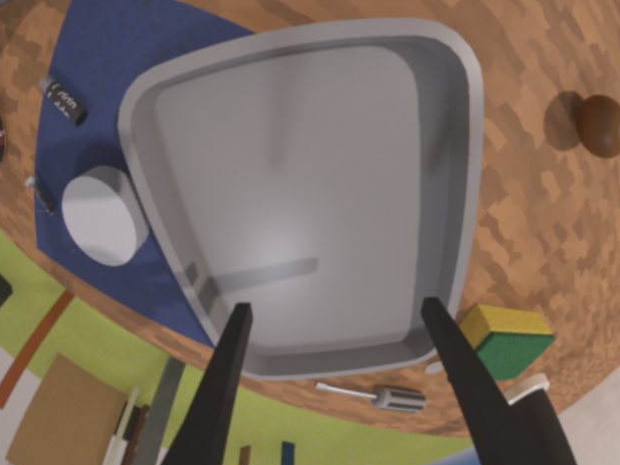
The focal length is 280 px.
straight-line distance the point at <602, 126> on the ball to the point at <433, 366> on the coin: 0.24 m
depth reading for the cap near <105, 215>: 0.131 m
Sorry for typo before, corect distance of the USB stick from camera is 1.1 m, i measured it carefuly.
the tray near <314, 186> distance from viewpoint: 0.14 m
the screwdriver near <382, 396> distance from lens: 0.23 m
